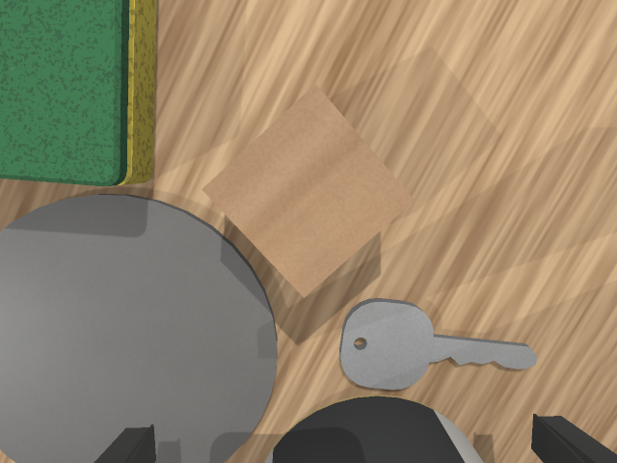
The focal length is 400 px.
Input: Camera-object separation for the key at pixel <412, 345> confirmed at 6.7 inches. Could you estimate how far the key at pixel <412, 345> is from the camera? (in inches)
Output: It's 6.7 inches, as stated.
